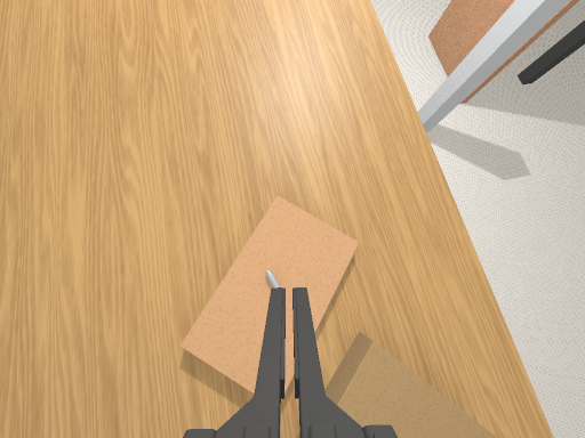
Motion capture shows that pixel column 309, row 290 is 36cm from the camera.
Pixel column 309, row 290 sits 36cm from the camera.
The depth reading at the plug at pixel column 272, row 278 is 34.9cm.
